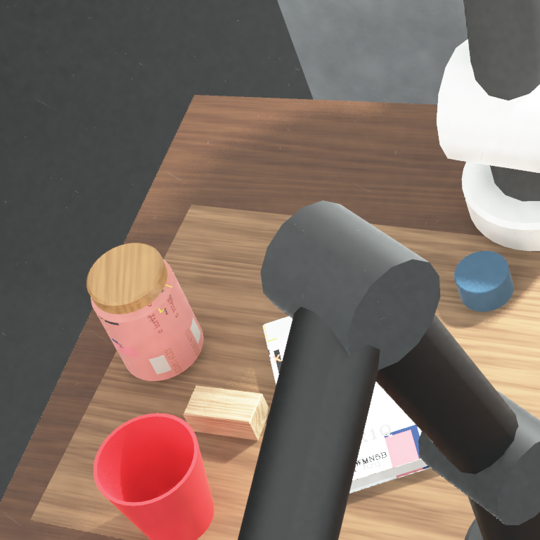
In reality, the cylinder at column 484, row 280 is 0.04 metres wide.
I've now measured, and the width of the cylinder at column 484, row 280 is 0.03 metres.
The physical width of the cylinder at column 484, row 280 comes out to 0.03 metres.
